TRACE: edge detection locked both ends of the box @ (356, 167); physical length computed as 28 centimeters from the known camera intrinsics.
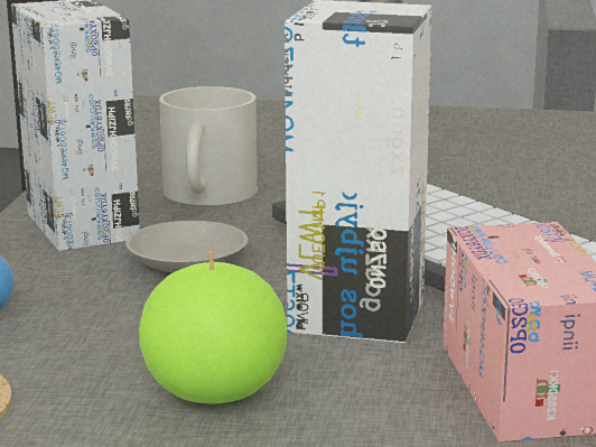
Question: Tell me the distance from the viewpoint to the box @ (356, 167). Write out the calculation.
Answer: Actual size = 28.0 cm, as given
Endpoints: (349, 337), (358, 2)
Size in pixels = sqrt((358 - 349)^2 + (337 - 2)^2) = 335 px
Focal length: about 1340 px
Distance = focal length * actual size / size in pixels = 1340 * 28.0 / 335 = 112.0 cm
